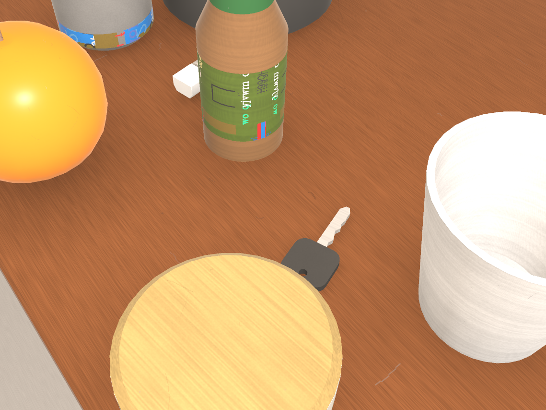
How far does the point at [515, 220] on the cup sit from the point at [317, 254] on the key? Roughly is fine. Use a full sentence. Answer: The Euclidean distance from the point at [317, 254] on the key to the point at [515, 220] on the cup measures 9 cm.
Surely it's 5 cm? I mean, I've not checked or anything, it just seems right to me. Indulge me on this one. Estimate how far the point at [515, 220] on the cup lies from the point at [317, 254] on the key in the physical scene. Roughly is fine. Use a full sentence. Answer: Measured in 3D, the distance from the point at [317, 254] on the key to the point at [515, 220] on the cup is 9 cm.
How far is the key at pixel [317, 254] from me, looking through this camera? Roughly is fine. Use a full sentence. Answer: Relative to the camera, the key at pixel [317, 254] sits at a depth of 29 cm.
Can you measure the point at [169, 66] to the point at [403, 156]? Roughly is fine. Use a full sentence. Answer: In the real scene, the point at [169, 66] and the point at [403, 156] are separated by 15 cm, point to point.
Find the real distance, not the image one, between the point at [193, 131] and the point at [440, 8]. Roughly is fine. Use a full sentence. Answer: The direct distance between the point at [193, 131] and the point at [440, 8] works out to 21 cm.
